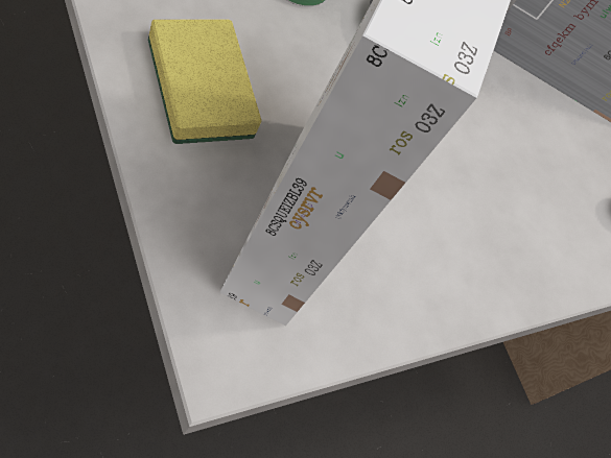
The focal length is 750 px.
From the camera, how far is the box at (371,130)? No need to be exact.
The depth is 0.37 m.
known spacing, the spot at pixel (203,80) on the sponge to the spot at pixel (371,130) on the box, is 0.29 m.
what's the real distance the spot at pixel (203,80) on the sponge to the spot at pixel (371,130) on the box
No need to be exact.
Straight line: 0.29 m.
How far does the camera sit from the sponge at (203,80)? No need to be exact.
It's 0.62 m away.
